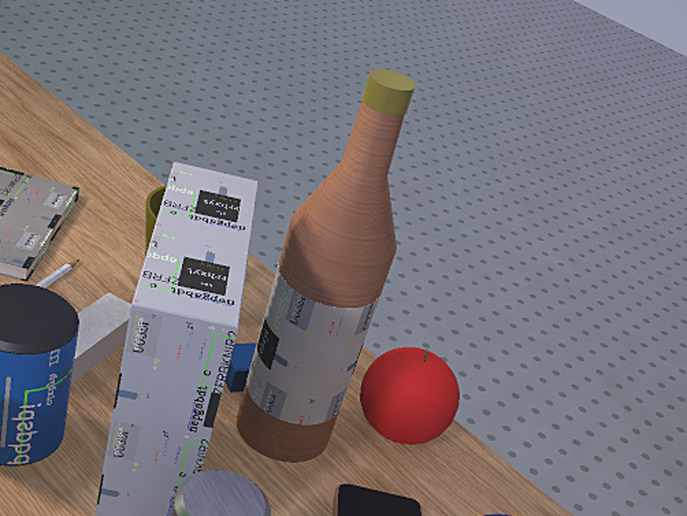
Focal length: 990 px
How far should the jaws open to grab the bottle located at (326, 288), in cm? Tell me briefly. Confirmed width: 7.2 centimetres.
7.2 centimetres
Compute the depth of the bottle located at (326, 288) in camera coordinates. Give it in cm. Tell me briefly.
The depth is 66.5 centimetres.
